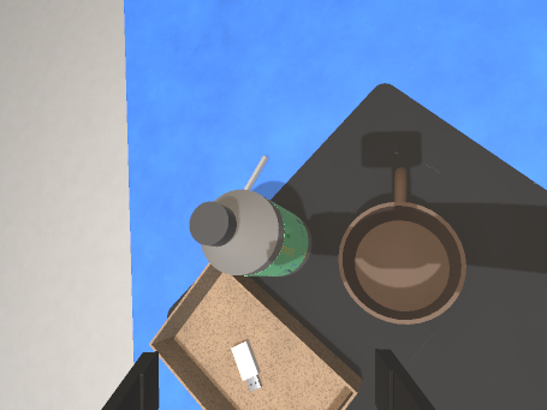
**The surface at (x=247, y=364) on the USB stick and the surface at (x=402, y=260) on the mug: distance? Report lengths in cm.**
18.2 cm

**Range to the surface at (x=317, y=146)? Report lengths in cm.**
40.6 cm

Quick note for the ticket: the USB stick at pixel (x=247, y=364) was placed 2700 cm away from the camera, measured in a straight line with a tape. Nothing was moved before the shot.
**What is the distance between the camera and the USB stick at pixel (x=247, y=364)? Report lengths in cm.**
It looks closer to 37.5 cm, so I'd double-check that 2700 cm.

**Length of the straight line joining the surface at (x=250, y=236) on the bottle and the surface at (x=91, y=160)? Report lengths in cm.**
152.7 cm

